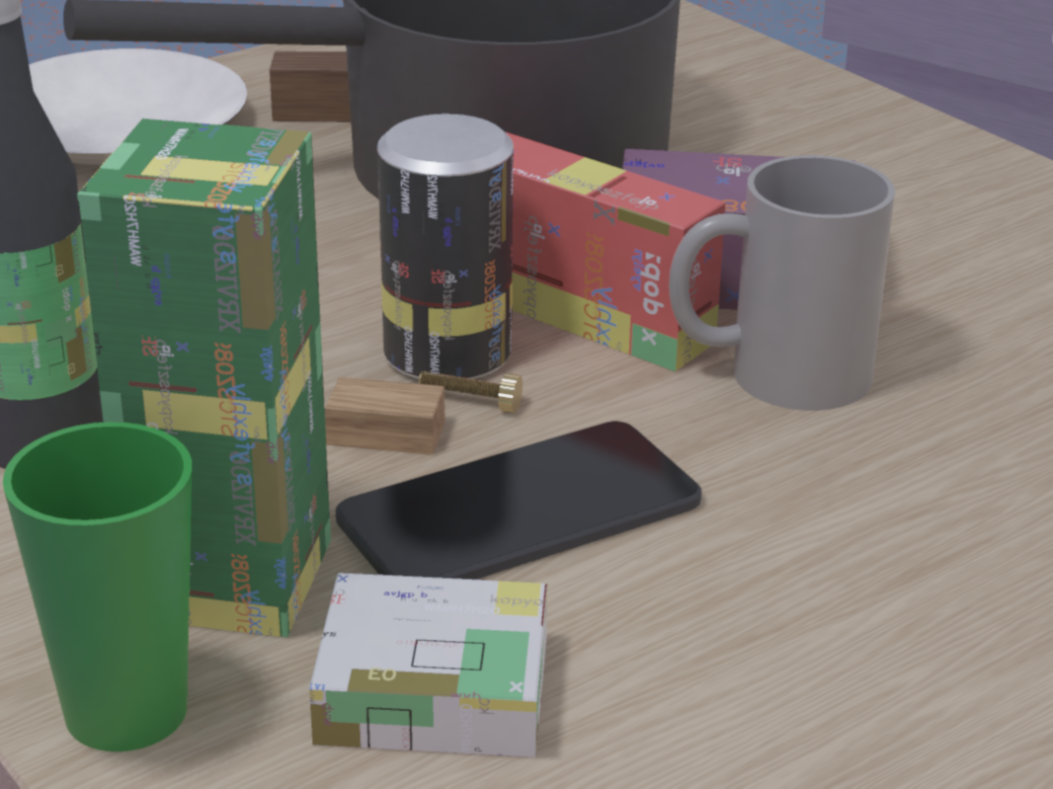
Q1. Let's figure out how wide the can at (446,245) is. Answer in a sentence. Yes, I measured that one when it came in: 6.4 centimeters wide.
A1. The true width of the can at (446,245) is 6.4 centimeters.

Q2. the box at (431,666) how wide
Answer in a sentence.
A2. The width of the box at (431,666) is 8.7 centimeters.

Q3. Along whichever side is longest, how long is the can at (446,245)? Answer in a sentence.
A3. The longest visible dimension of the can at (446,245) is 12.7 centimeters.

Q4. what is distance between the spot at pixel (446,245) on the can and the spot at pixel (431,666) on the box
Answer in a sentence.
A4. In the real scene, the spot at pixel (446,245) on the can and the spot at pixel (431,666) on the box are separated by 25.9 centimeters, point to point.

